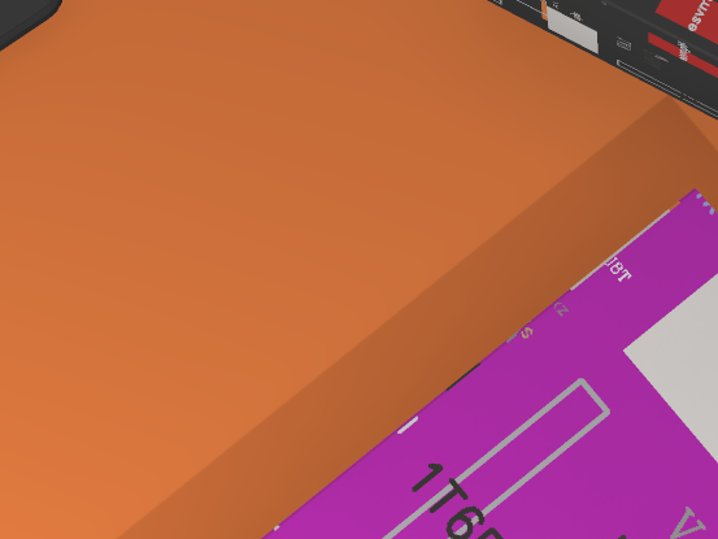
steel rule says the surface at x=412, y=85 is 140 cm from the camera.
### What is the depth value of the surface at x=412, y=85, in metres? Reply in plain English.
Based on your figure, 1.4 metres.

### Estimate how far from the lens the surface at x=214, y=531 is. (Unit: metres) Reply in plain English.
That's 1.37 metres.

